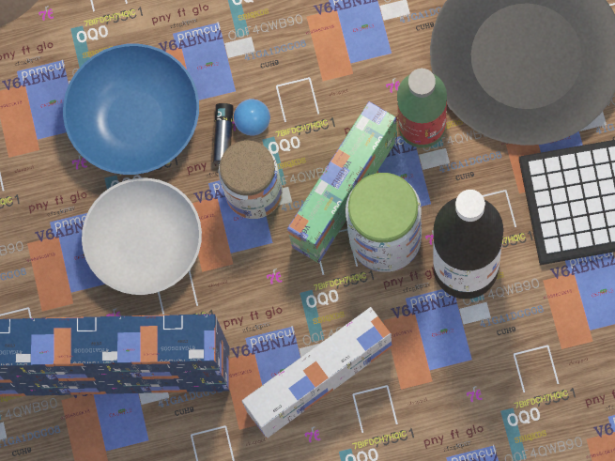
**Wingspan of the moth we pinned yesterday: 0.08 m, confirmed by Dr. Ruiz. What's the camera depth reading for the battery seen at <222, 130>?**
Approx. 2.75 m

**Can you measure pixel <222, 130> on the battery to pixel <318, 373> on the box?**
Approx. 0.33 m

